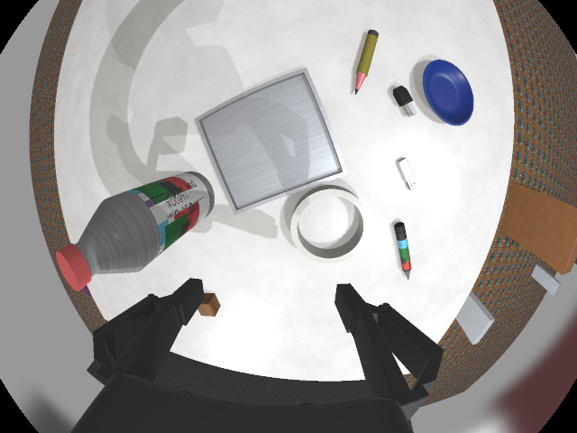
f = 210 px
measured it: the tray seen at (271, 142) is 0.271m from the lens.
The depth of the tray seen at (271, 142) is 0.271m.
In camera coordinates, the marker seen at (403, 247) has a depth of 0.292m.
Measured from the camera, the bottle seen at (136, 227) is 0.148m away.
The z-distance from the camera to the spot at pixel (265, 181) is 0.291m.
